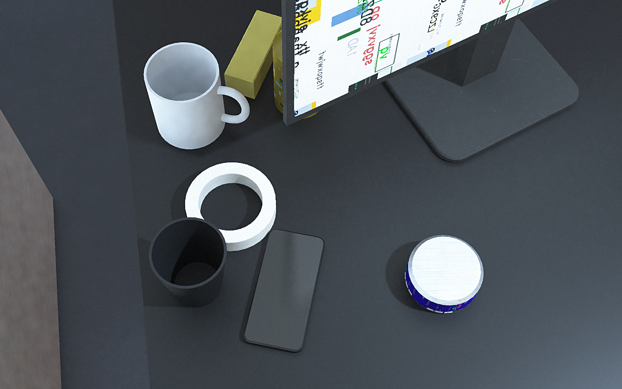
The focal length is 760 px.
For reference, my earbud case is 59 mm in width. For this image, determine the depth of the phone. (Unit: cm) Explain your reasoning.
Real size ≈ 6.8 cm
Endpoints: (255, 284), (314, 296)
Size in the image = √((314 - 255)² + (296 - 284)²) = 60 px
Distance from the camera = focal length · real size / size in the image = 760 · 6.8 / 60 = 86.1 cm
